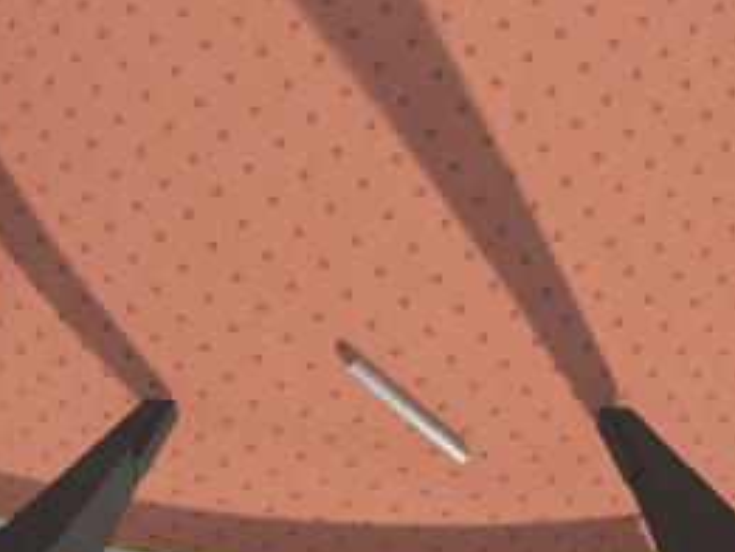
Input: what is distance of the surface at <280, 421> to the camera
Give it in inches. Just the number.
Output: 6.2
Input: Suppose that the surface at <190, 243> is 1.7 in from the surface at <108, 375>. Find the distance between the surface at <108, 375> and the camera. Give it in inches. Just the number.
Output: 6.3
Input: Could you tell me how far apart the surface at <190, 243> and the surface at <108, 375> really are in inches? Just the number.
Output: 1.7
